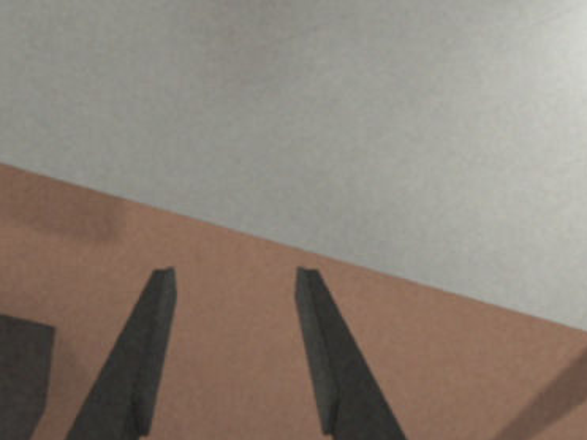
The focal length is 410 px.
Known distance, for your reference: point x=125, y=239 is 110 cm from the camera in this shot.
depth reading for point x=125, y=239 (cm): 110
